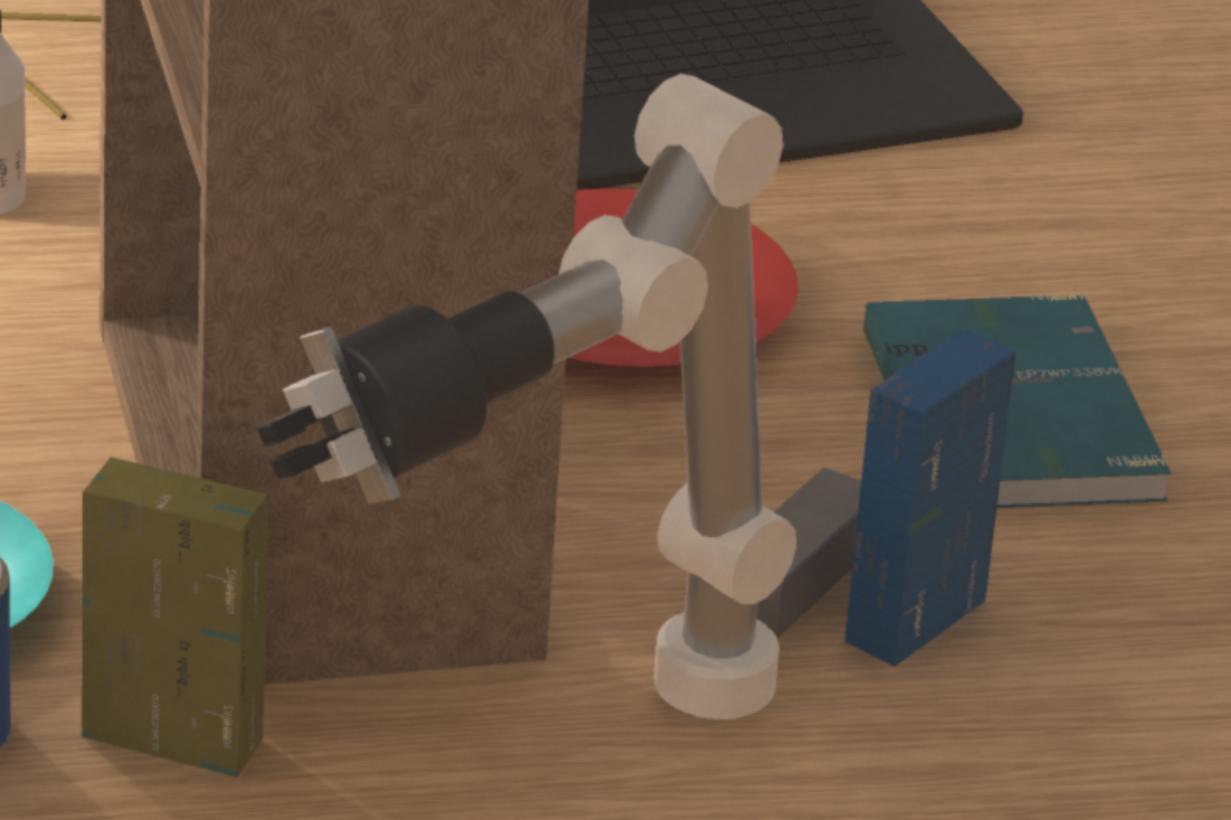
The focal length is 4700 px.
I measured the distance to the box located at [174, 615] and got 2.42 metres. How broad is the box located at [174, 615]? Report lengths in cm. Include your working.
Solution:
Distance = 242.0 cm, as given
Edge pixels: (82, 614), (264, 619)
Span in the image = √((264 - 82)² + (619 - 614)²) = 182 px
Actual span = distance · span in the image / focal length = 242.0 · 182 / 4700 = 9.4 cm
